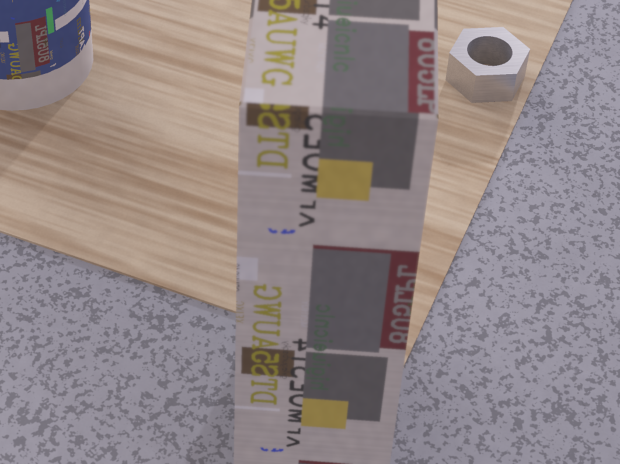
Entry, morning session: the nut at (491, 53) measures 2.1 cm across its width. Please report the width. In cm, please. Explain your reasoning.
Physical size ≈ 2.1 cm (from the question)
So the width is 2.1 cm.
